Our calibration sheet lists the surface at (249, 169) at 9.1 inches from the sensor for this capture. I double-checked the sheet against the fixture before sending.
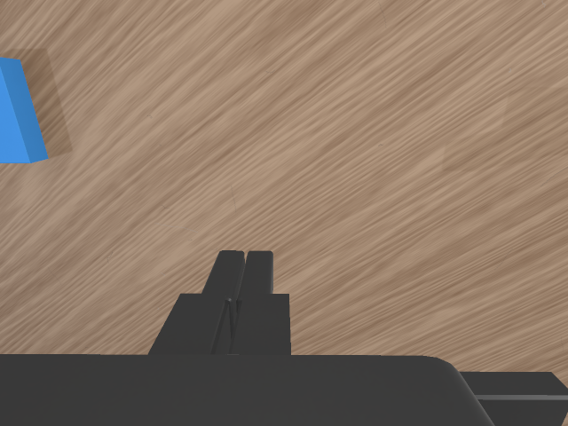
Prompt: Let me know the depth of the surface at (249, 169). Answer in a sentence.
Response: Relative to the camera, the surface at (249, 169) sits at a depth of 9.1 inches.

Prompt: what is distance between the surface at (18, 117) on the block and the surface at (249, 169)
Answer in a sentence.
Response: The vector from the surface at (18, 117) on the block to the surface at (249, 169) has a length of 6.3 inches.

